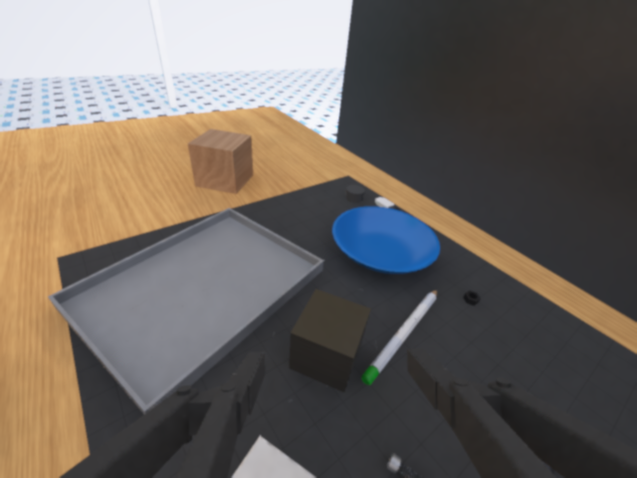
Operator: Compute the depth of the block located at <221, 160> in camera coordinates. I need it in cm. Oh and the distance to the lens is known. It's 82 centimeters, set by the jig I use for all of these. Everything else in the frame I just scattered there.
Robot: 82 centimeters
